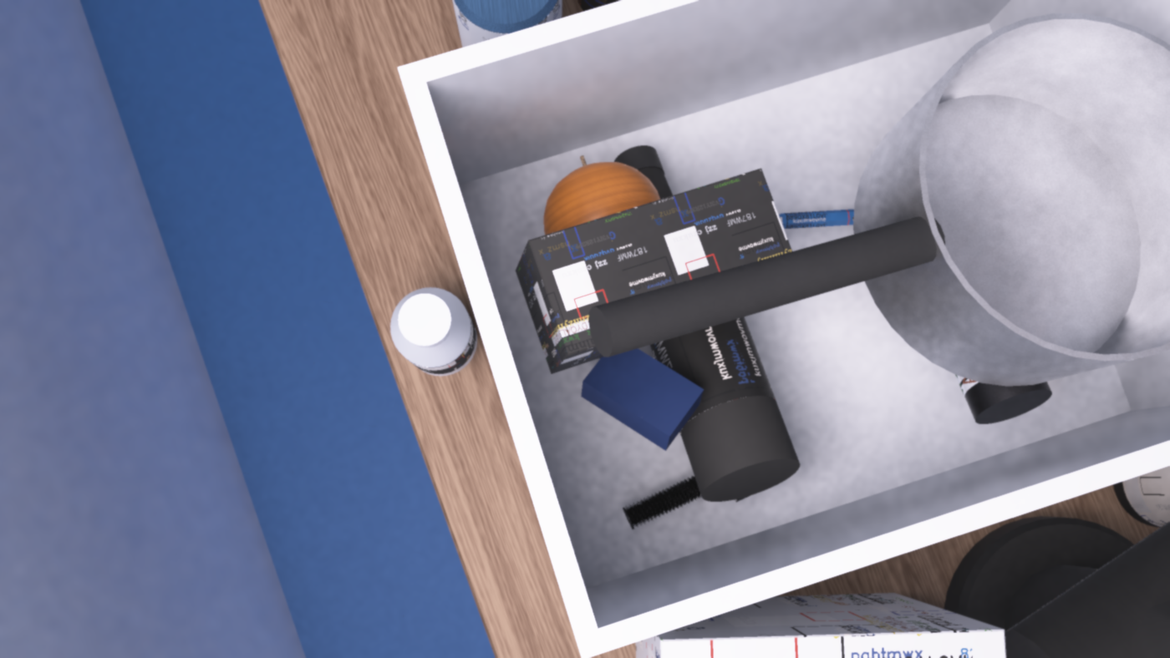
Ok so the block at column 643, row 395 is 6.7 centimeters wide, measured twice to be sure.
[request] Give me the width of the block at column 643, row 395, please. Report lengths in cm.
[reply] 6.7 centimeters.
